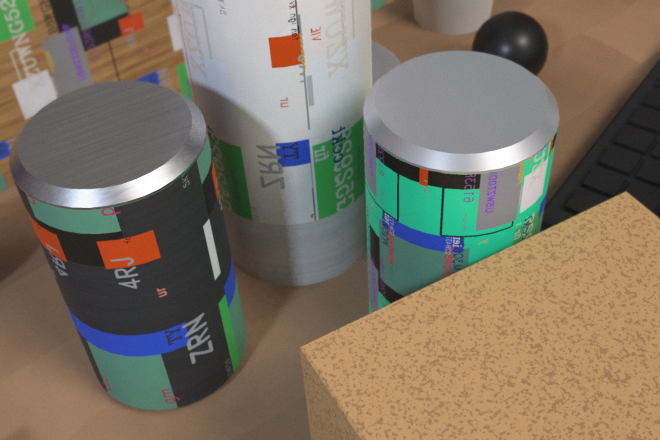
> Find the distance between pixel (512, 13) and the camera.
The distance between the lens and pixel (512, 13) is 47 centimeters.
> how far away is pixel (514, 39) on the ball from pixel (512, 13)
Between pixel (514, 39) on the ball and pixel (512, 13), the distance is 2 centimeters.
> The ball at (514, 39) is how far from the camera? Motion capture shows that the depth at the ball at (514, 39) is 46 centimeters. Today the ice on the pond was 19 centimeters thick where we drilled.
Measured from the camera, the ball at (514, 39) is 46 centimeters away.
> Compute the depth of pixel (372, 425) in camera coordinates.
Measured from the camera, pixel (372, 425) is 23.6 centimeters away.
